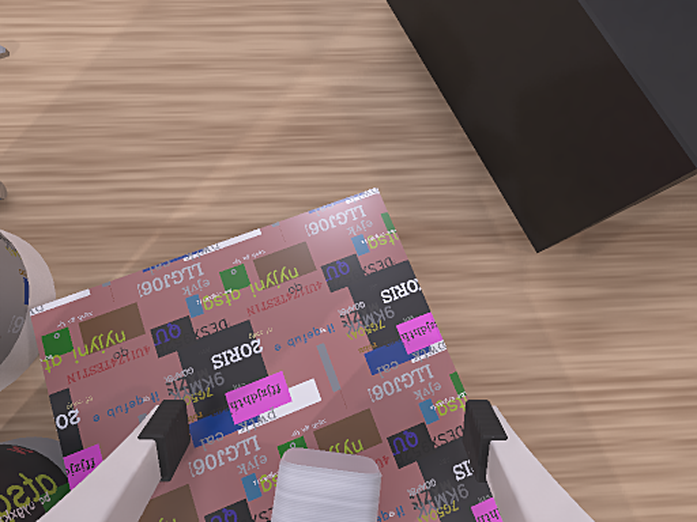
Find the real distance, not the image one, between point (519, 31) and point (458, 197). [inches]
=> approx. 2.6 inches
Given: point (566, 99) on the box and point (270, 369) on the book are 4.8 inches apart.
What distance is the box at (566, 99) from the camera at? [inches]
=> approx. 5 inches
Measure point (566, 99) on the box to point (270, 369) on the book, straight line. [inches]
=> 4.8 inches
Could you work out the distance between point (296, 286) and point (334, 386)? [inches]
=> approx. 1.4 inches
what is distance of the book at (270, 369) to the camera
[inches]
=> approx. 5.4 inches
